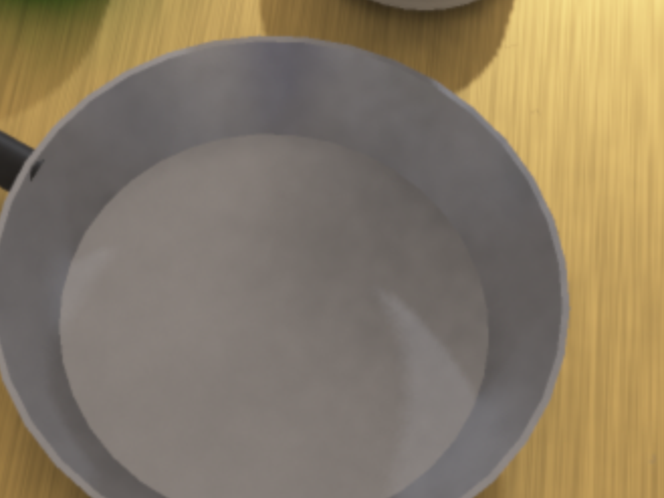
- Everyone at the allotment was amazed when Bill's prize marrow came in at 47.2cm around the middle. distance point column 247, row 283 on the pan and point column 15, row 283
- Looks like 10.3cm.
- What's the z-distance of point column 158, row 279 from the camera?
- The depth is 73.8cm.
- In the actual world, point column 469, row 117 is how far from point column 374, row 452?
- Just about 15.2cm.
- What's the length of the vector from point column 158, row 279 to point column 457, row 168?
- Somewhere around 14.1cm.
